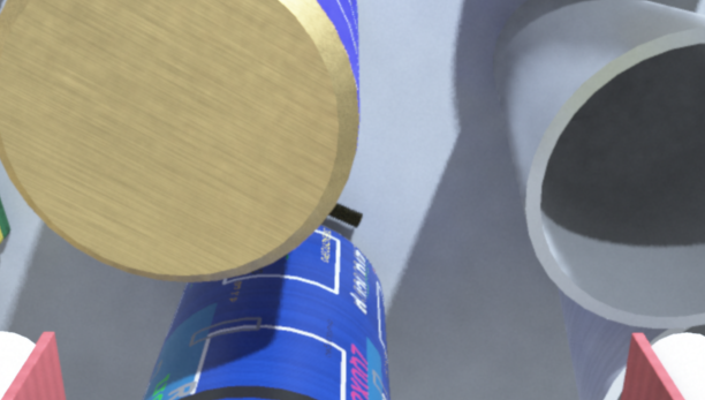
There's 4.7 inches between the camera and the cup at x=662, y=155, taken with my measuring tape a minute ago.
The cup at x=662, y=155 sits 4.7 inches from the camera.
